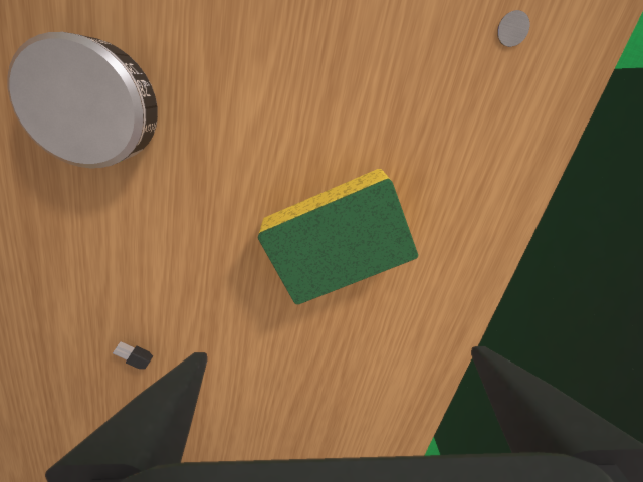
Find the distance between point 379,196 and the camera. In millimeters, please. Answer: 263 mm
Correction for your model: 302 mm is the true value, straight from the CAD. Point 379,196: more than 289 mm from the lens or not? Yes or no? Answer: yes
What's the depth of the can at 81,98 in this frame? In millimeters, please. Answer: 265 mm
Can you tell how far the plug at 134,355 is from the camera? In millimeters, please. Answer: 401 mm
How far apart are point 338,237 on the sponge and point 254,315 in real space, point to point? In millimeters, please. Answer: 154 mm
